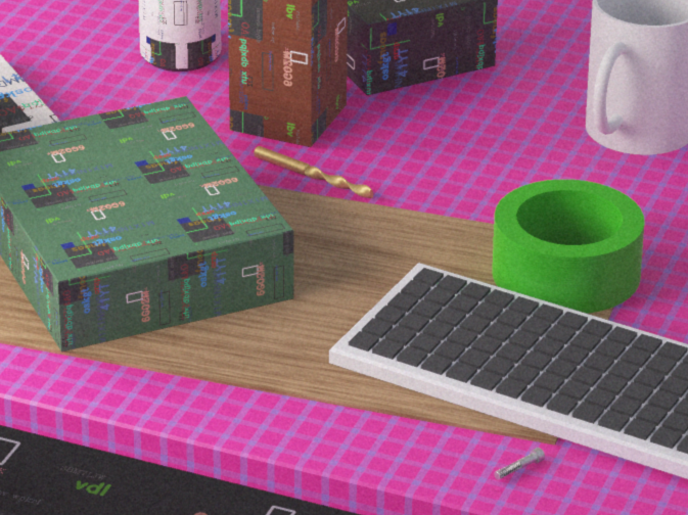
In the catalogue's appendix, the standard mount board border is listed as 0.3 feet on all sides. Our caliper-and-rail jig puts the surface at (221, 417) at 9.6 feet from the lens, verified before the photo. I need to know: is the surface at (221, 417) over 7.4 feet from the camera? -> yes
